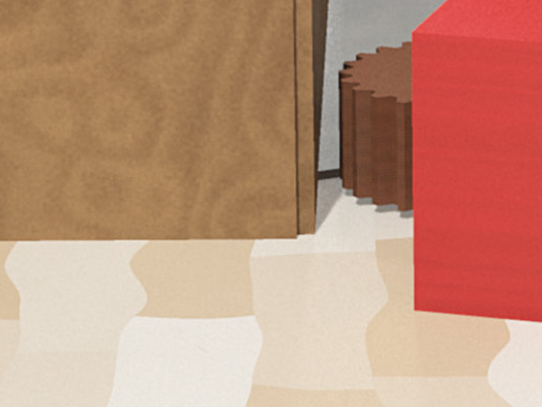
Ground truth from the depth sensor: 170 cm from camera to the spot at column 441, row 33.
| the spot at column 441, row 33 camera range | 170 cm |
